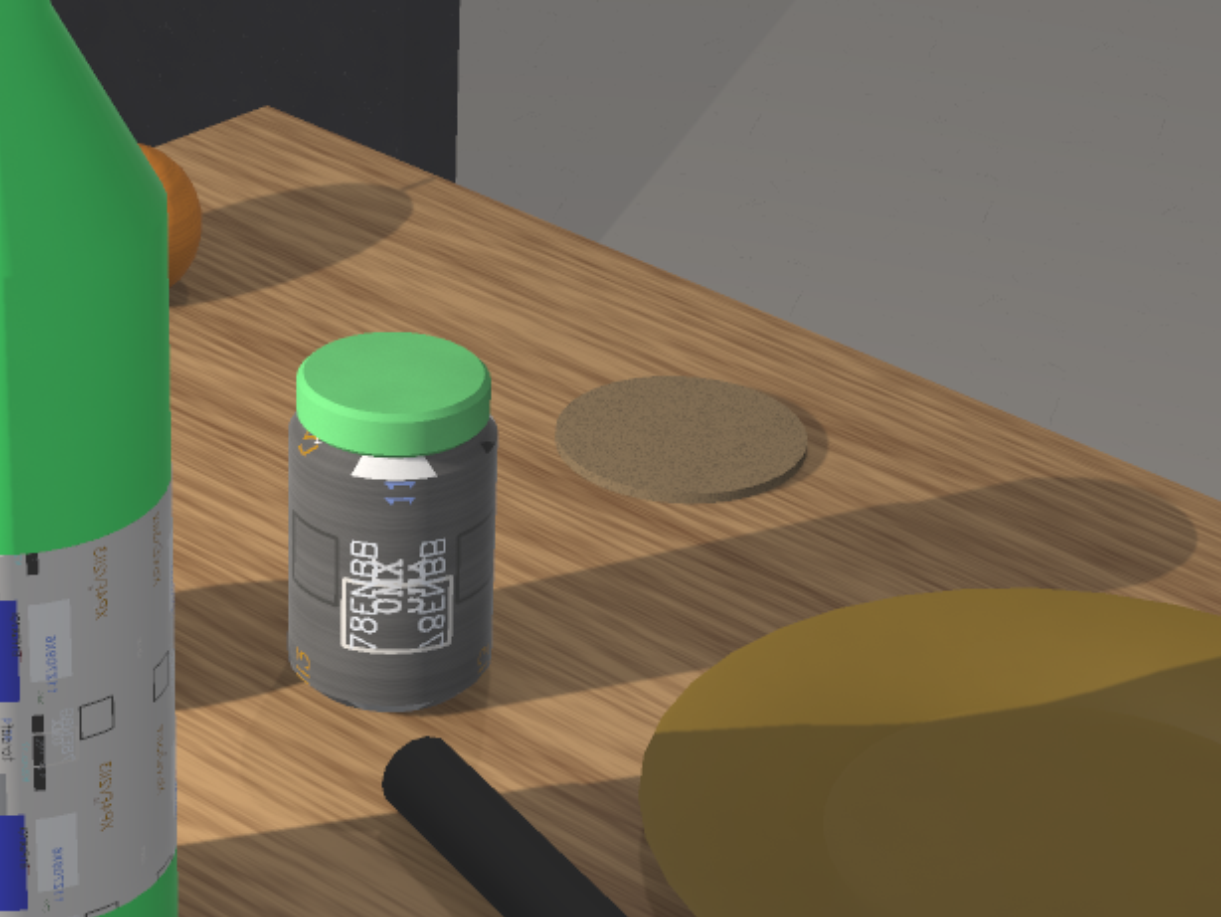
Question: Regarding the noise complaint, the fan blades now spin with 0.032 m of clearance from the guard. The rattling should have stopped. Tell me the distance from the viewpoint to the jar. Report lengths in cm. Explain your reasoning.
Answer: Real size ~ 6.3 cm
Opposite edges: (289, 522), (494, 522)
Apparent size = 494 - 289 = 205 px
Focal length ~ 3920 px
Depth = focal length * real size / apparent size = 3920 * 6.3 / 205 = 120.5 cm
